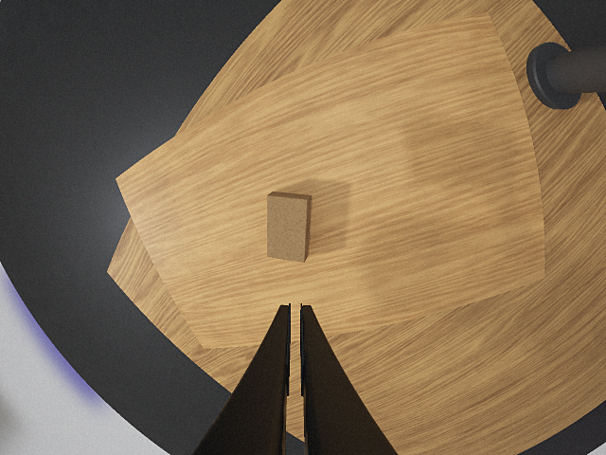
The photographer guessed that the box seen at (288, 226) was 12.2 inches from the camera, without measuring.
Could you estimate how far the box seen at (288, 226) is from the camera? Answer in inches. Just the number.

14.4

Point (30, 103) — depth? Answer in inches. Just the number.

53.9

